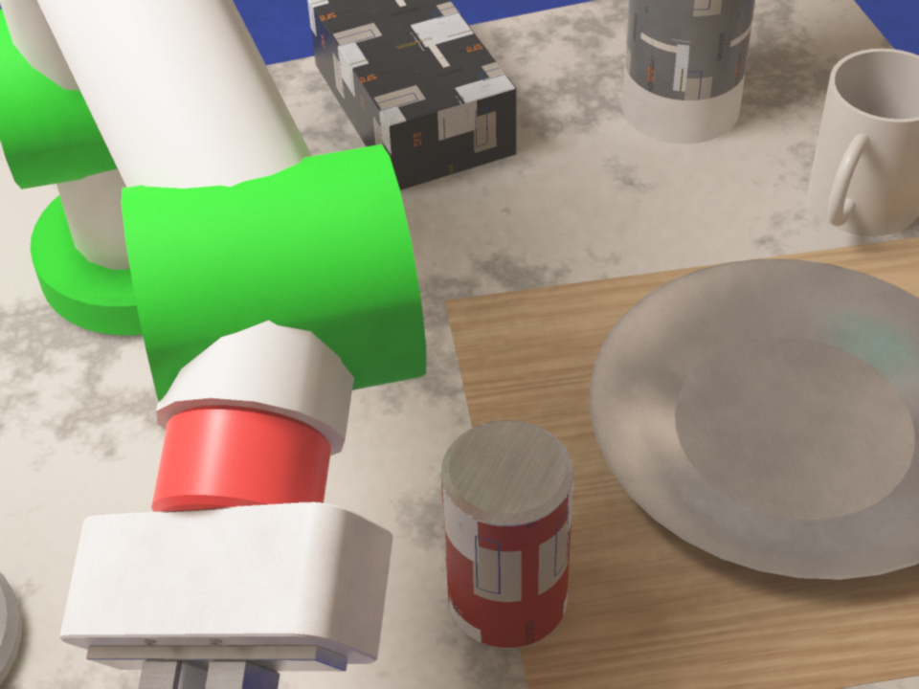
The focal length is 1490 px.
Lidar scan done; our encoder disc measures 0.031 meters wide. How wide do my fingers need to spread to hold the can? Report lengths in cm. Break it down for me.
Distance from the camera ~ 75.8 cm
Opposite edges: (444, 534), (570, 534)
Apparent size = 570 - 444 = 126 px
True size = distance from the camera * apparent size / focal length = 75.8 * 126 / 1490 = 6.4 cm
